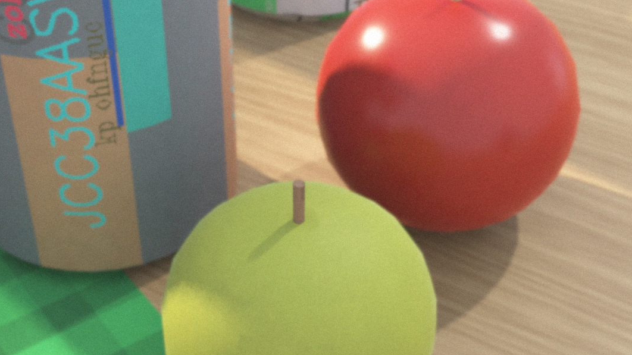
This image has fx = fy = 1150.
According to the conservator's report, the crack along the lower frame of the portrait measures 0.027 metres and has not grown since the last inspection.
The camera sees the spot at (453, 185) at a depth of 0.29 metres.
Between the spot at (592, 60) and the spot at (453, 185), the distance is 0.13 metres.
